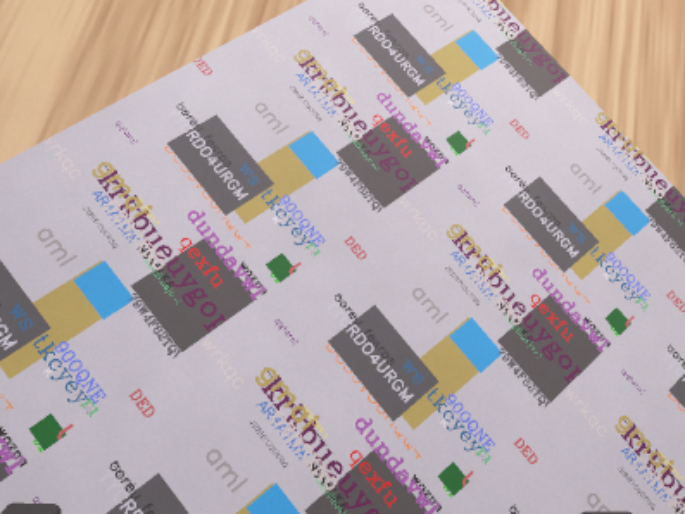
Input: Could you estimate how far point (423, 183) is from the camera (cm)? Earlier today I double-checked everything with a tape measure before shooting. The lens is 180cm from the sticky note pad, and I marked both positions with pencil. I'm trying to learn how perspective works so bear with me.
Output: 23.4
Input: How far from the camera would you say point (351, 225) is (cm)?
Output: 22.2
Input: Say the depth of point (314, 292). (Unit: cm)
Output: 21.1
